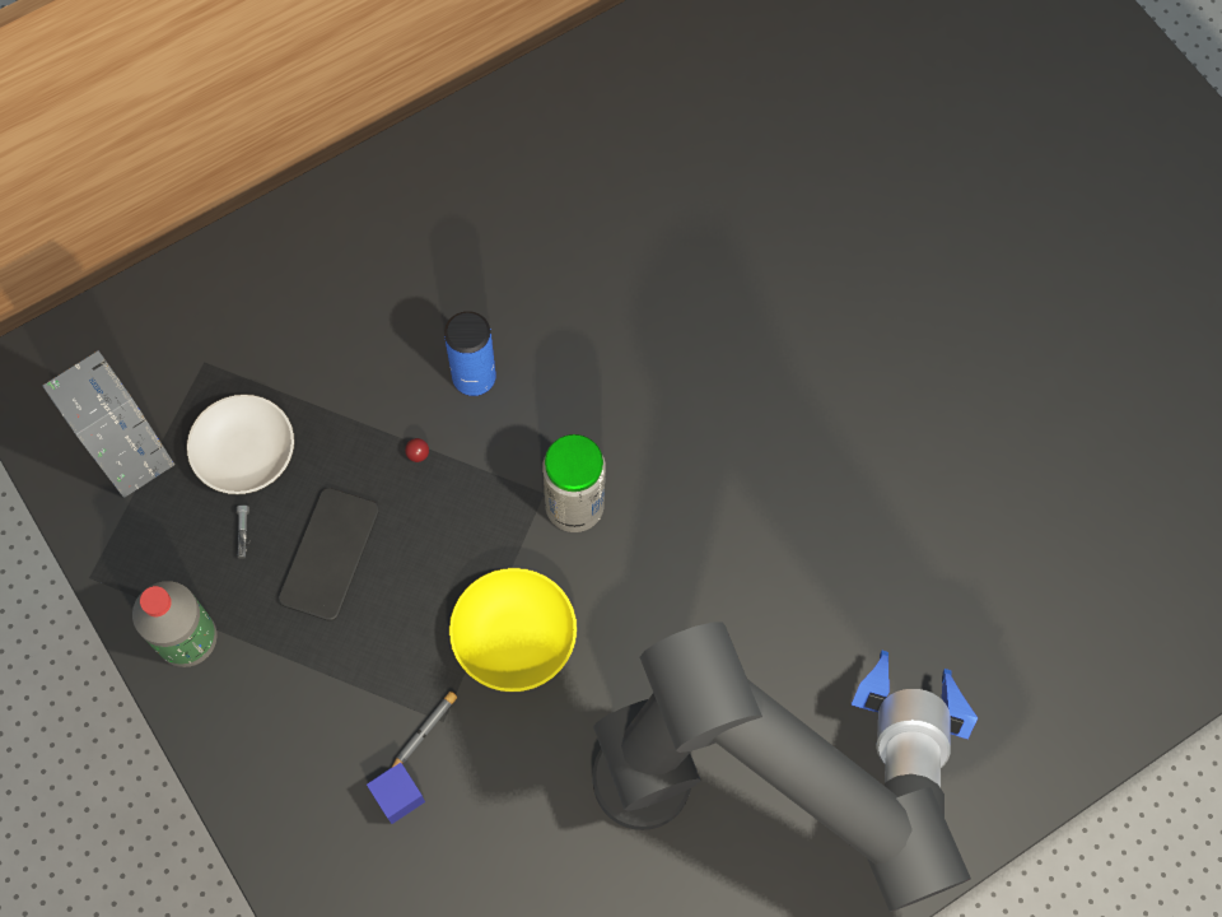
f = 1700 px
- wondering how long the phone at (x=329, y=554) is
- 0.15 meters
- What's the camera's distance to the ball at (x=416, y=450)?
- 2.01 meters
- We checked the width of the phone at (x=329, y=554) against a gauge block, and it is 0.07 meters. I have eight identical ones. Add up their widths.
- 0.56 meters
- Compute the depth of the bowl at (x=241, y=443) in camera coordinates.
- 1.97 meters
